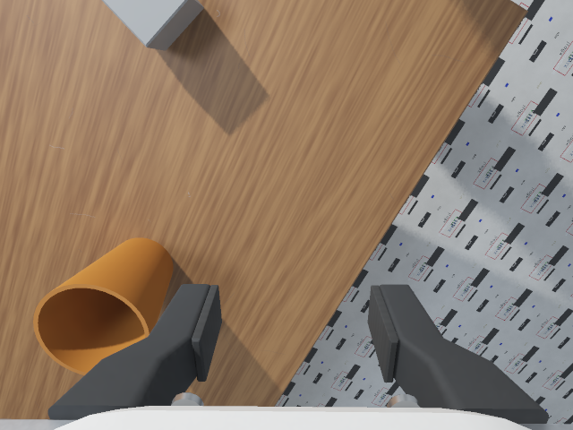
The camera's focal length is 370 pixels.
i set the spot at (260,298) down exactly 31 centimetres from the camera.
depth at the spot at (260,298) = 31 centimetres
